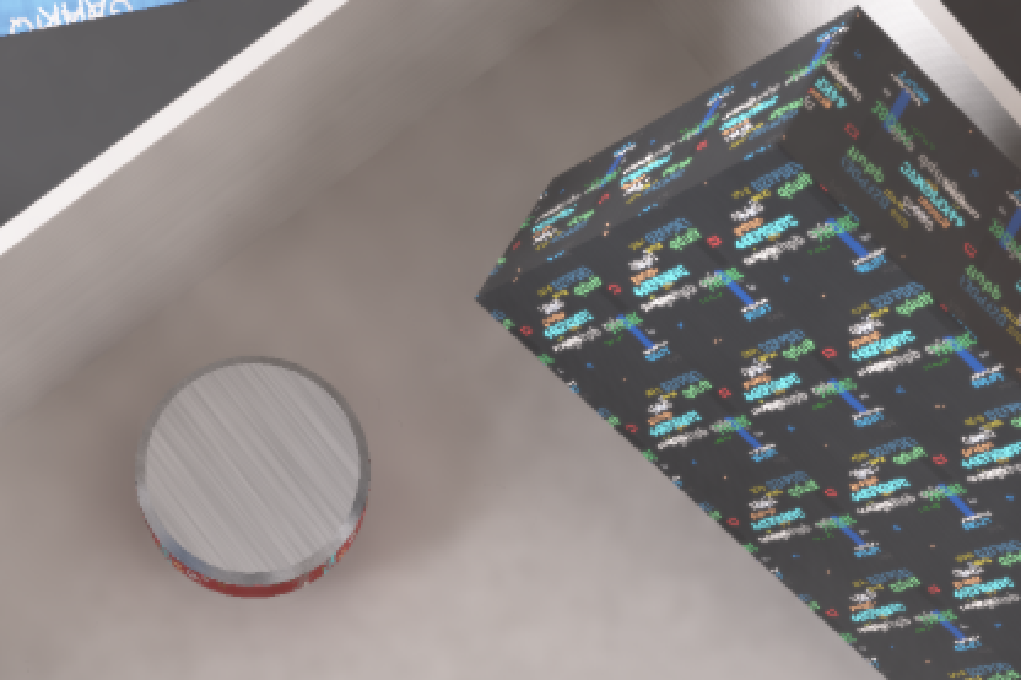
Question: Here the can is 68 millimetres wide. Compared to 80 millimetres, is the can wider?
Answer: no

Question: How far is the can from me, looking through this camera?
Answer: 684 millimetres

